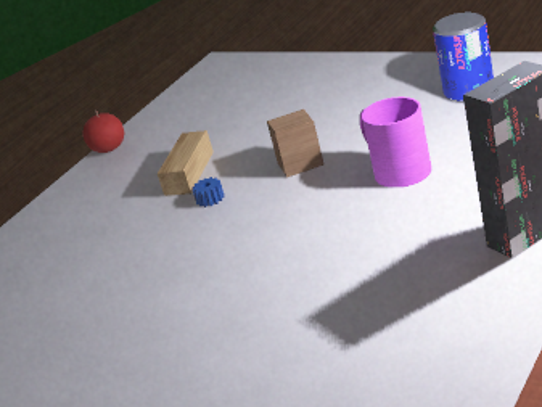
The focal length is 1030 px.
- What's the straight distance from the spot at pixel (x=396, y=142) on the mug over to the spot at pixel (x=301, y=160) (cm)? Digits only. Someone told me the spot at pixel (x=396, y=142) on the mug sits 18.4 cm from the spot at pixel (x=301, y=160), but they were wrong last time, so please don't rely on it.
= 16.5
